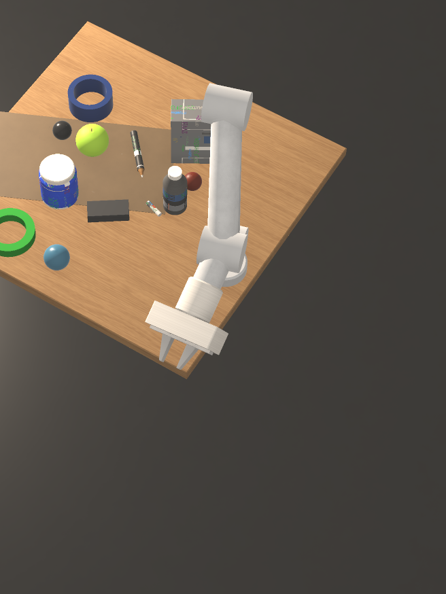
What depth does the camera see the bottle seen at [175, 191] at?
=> 341 cm
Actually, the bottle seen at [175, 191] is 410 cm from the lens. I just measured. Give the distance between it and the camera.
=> 410 cm
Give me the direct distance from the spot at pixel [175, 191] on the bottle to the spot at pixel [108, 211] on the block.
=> 19 cm
